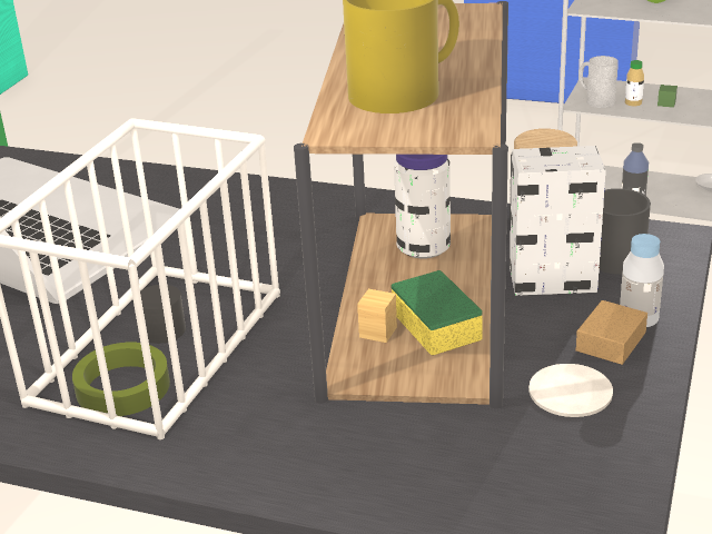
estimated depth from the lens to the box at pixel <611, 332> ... 1.26 m.
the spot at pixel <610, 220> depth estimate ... 1.37 m.
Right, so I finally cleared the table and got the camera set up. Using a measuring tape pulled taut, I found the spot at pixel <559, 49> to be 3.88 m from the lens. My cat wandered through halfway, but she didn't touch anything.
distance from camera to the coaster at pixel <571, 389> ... 1.3 m.
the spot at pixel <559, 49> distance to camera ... 3.88 m.
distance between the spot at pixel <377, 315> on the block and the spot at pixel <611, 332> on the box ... 0.27 m.
